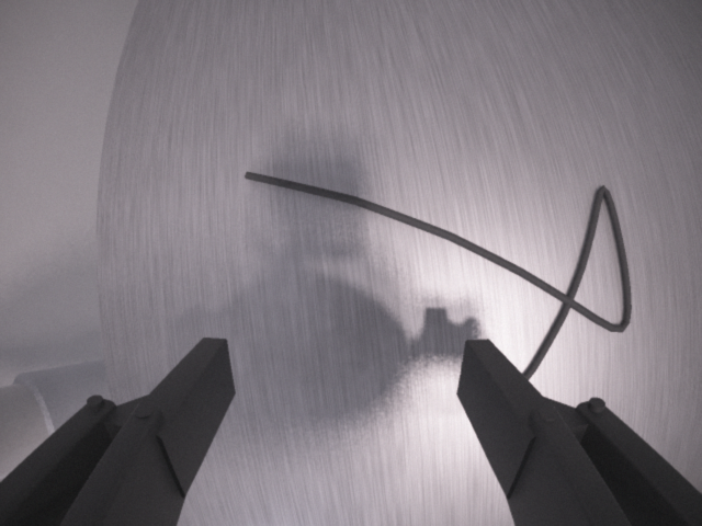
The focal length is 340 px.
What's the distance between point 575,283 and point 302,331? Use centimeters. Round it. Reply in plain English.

From point 575,283 to point 302,331 it is 14 cm.

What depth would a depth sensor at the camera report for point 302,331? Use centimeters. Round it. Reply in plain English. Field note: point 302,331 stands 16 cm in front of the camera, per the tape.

Point 302,331 sits 16 cm from the camera.

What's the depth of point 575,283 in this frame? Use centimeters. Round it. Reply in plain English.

Measured from the camera, point 575,283 is 14 cm away.

